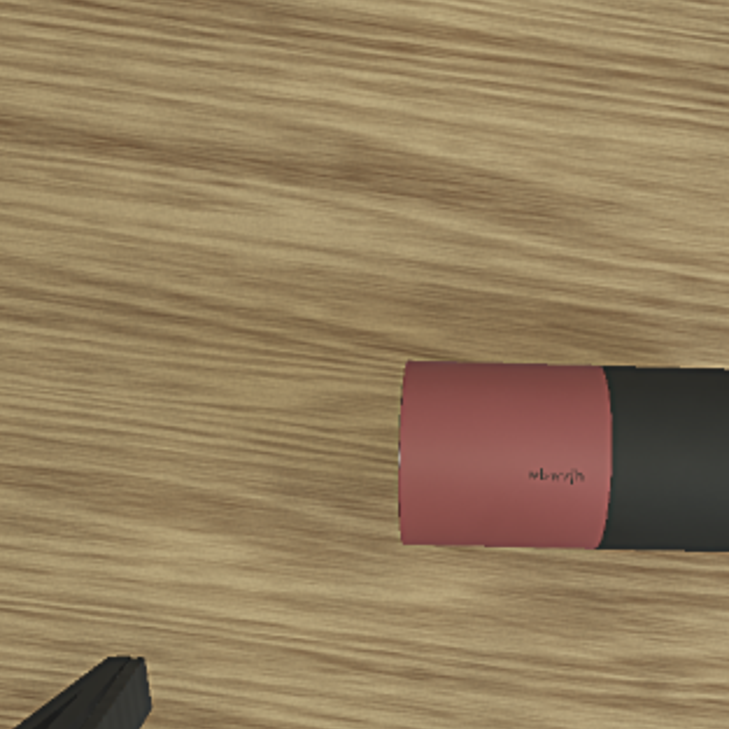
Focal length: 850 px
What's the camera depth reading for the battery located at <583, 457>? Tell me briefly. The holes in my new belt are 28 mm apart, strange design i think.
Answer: About 132 mm.
